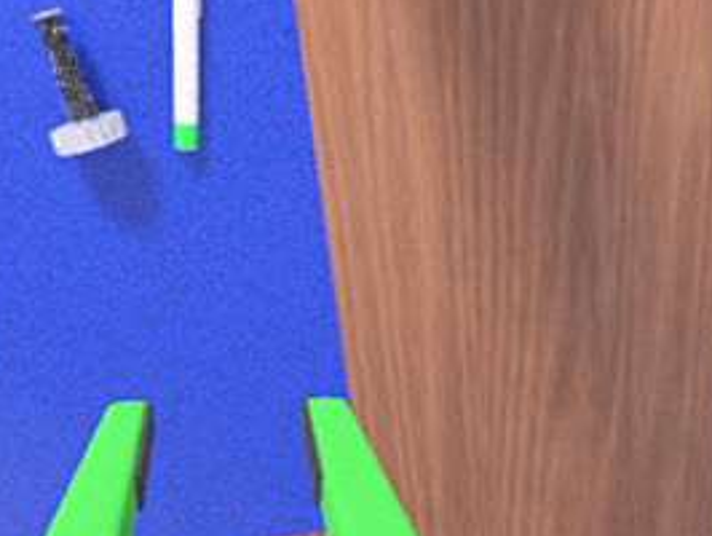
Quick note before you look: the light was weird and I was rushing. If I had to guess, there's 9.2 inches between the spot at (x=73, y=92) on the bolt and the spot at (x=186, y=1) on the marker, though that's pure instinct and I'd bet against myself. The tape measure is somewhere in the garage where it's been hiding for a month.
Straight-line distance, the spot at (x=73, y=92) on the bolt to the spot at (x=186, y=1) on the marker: 2.9 inches.
